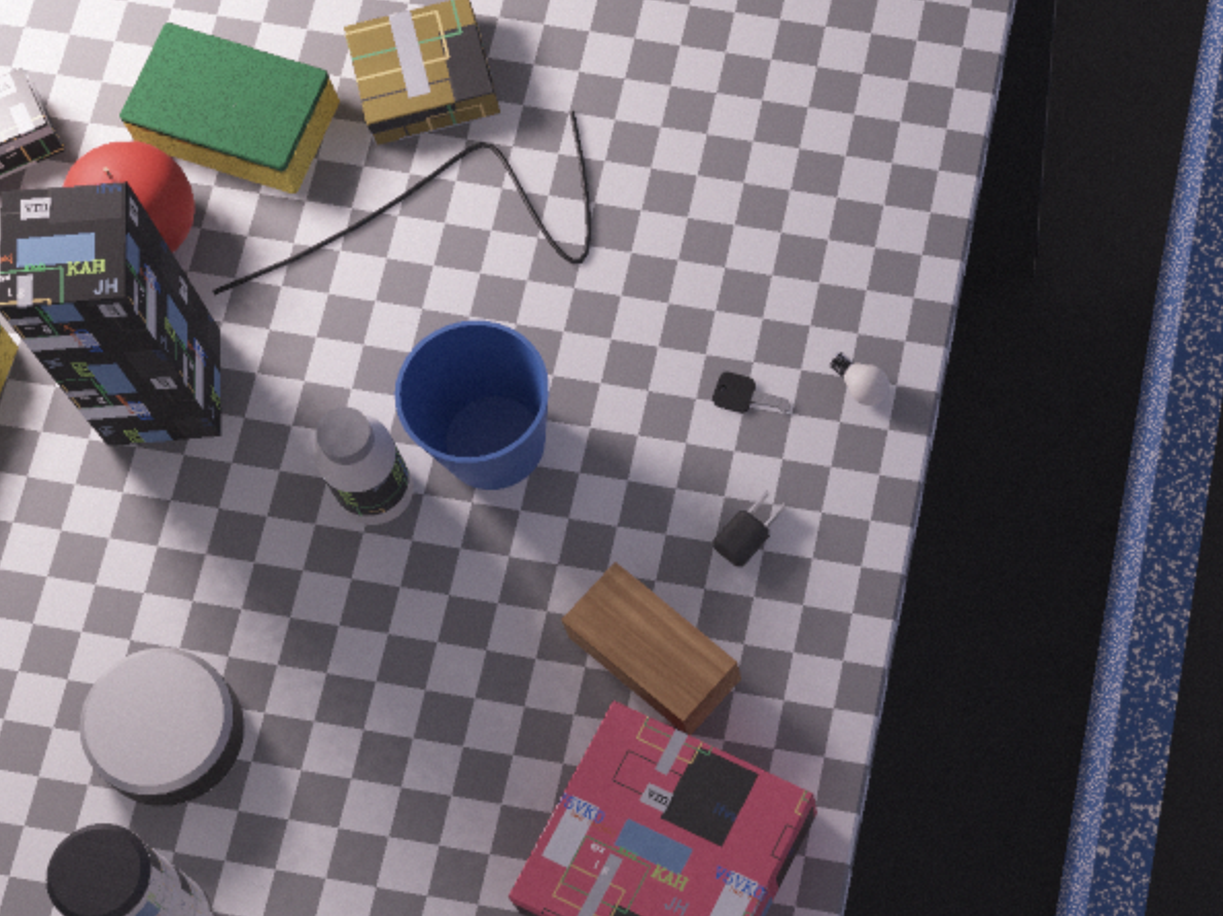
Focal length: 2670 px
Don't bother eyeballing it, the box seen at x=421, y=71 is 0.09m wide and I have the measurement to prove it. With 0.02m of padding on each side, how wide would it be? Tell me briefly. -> It works out to 0.13m.
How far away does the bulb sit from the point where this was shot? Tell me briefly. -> The camera is 1.8m from the bulb.
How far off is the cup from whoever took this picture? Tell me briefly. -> 1.81m.
